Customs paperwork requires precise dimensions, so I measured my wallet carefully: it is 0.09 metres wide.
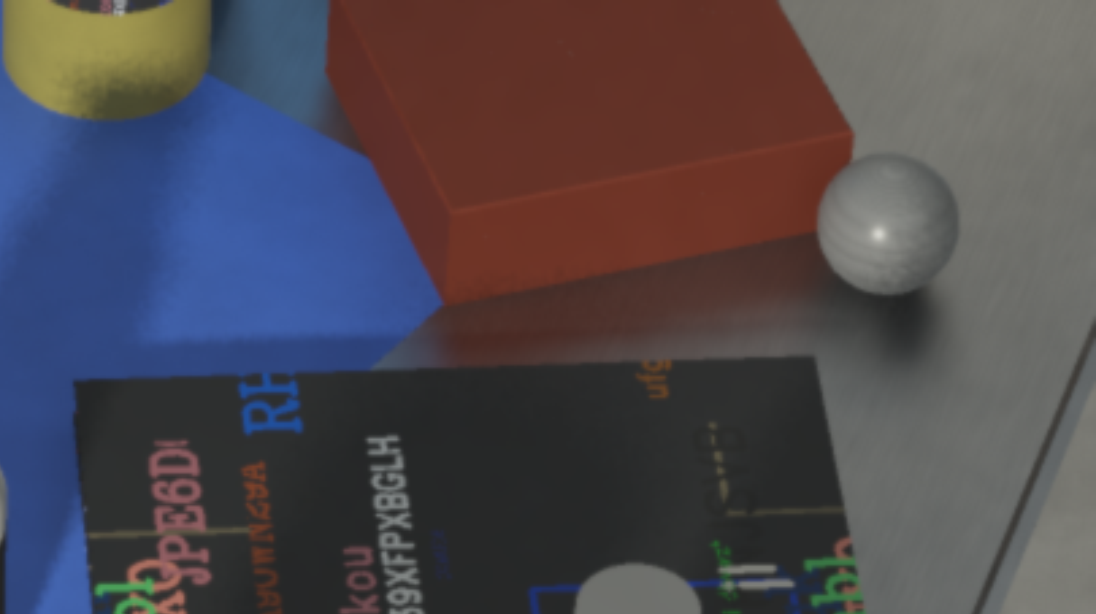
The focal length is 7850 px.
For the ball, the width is 0.04 metres.
